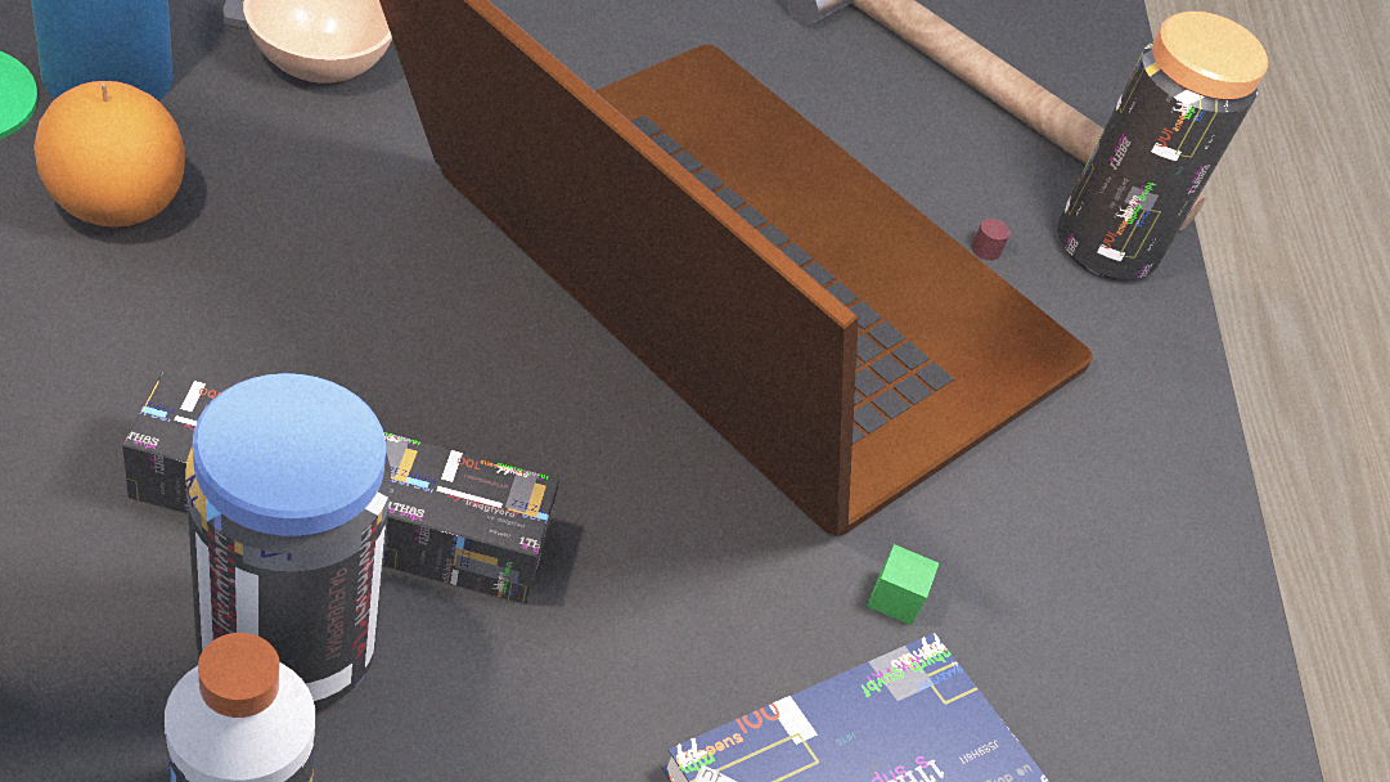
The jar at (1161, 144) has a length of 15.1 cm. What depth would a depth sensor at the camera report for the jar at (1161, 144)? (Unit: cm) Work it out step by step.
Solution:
Real size ≈ 15.1 cm, as given
Opposite edges: (1099, 274), (1226, 20)
Apparent size = √((1226 − 1099)² + (274 − 20)²) = 284 px
Focal length ≈ 1640 px
Depth = focal length × real size / apparent size = 1640 × 15.1 / 284 = 87.2 cm
